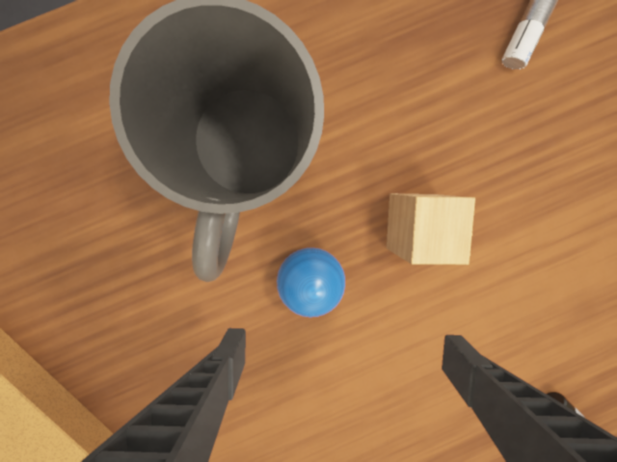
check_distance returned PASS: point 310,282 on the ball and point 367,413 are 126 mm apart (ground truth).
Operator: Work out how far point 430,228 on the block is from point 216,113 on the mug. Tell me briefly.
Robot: From point 430,228 on the block to point 216,113 on the mug it is 139 mm.
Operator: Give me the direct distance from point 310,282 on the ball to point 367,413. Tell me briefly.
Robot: The distance from point 310,282 on the ball to point 367,413 is 126 mm.
